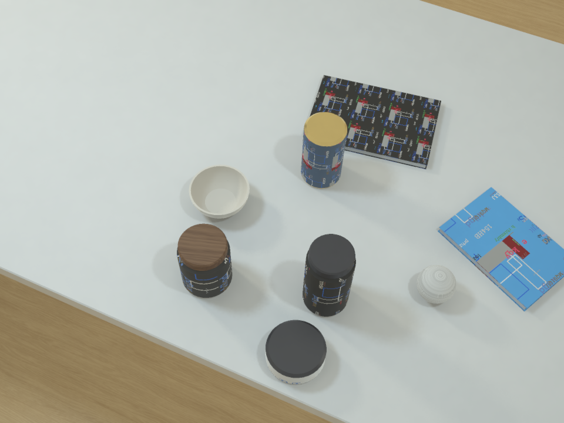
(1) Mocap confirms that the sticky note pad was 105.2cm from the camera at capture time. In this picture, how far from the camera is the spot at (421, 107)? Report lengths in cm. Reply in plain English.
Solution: The spot at (421, 107) sits 126.5cm from the camera.
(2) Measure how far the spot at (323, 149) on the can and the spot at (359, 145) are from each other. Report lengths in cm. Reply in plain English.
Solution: Taking depth into account, the spot at (323, 149) on the can and the spot at (359, 145) are 14.5cm apart.
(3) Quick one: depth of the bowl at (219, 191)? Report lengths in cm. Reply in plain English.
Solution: The z-distance from the camera to the bowl at (219, 191) is 117.5cm.
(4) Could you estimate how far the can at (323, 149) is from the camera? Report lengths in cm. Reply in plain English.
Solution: The distance between the lens and the can at (323, 149) is 109.2cm.
